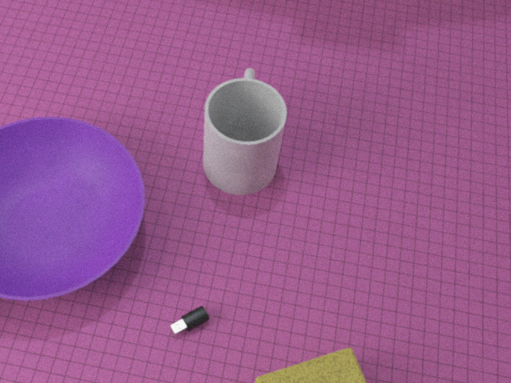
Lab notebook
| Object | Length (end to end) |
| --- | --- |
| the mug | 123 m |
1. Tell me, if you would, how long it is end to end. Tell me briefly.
Roughly 123 mm. The 123 m figure must have the wrong number or unit.
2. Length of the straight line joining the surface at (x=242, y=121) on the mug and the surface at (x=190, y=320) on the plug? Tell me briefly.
Looks like 215 mm.
